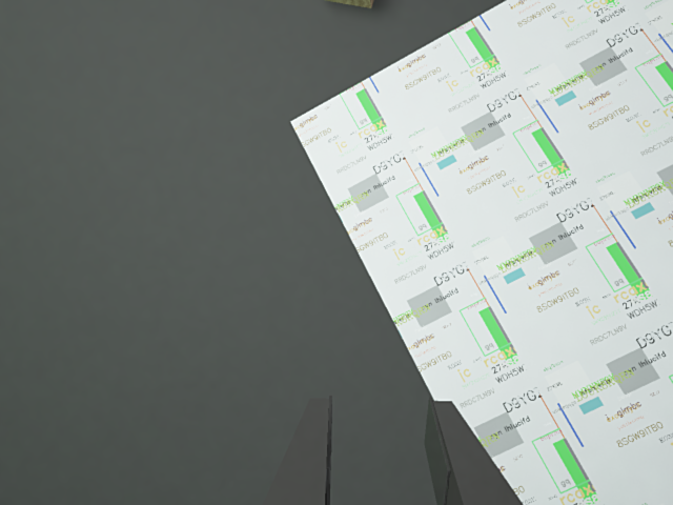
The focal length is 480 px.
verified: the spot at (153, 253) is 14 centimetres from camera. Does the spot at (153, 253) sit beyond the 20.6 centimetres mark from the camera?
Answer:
No.
